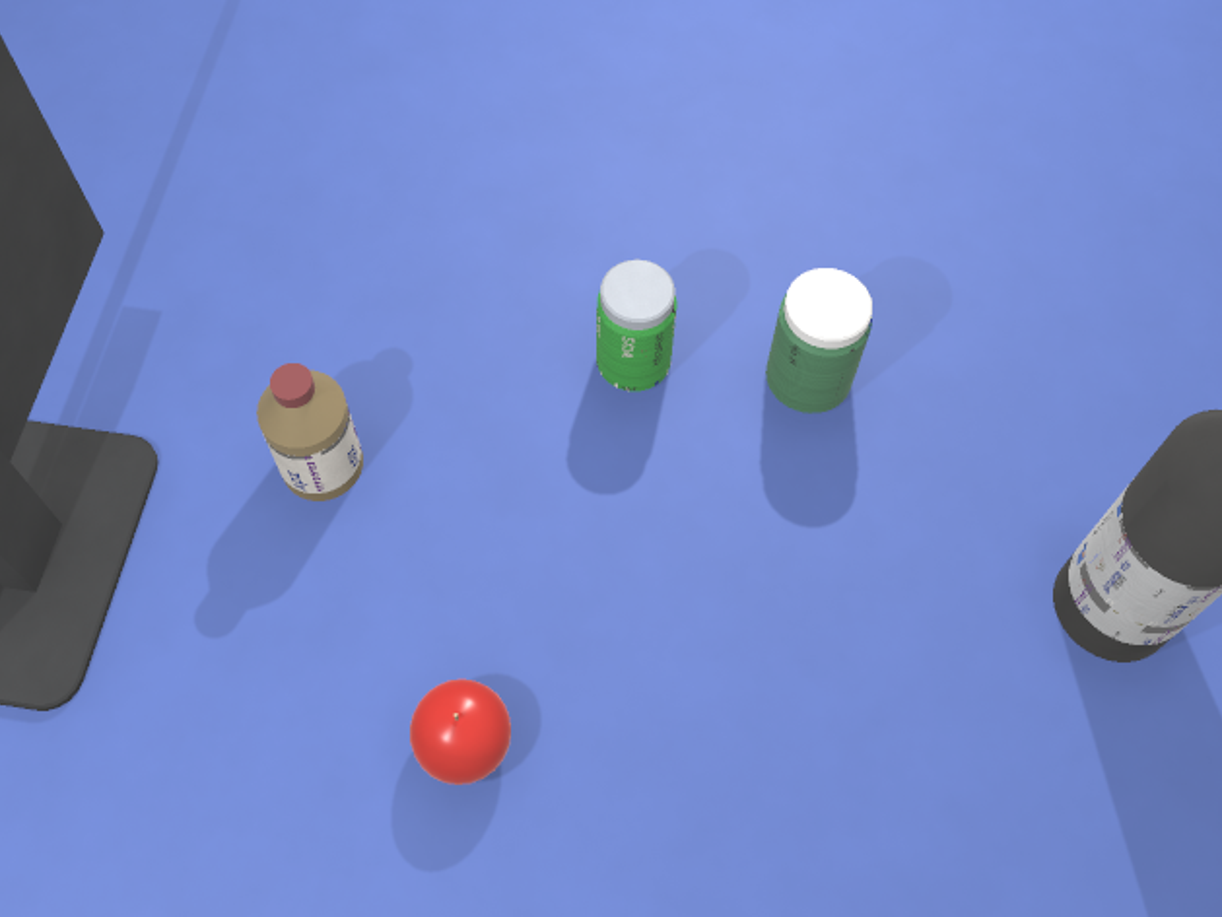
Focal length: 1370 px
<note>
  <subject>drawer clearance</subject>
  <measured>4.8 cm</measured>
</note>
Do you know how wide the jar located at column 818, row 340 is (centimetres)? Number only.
6.8
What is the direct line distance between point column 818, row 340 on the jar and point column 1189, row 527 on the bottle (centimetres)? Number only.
29.2
